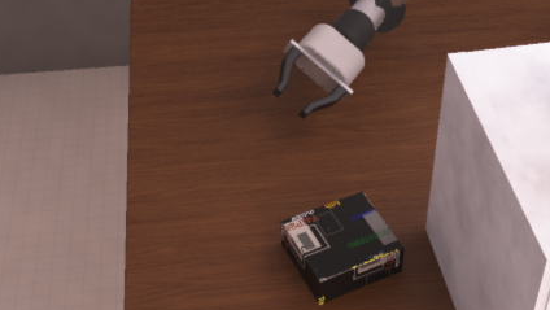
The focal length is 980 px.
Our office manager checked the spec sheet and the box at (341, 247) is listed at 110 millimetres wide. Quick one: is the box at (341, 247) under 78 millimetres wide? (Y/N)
N
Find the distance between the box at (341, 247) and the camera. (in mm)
1057
